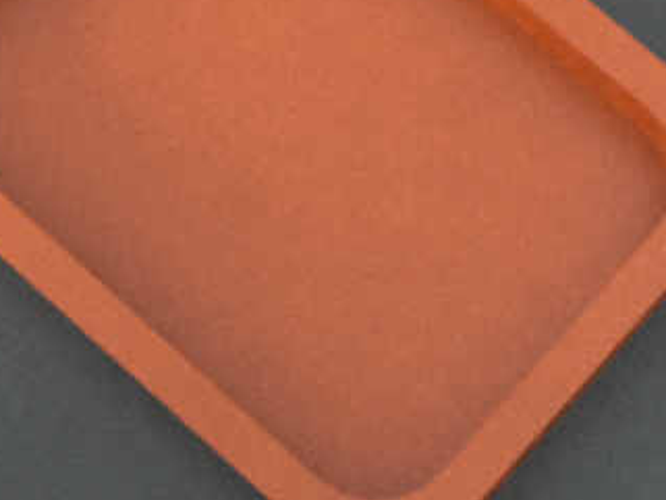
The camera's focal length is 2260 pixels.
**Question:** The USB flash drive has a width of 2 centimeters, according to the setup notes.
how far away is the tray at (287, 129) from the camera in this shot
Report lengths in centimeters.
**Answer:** 36 centimeters

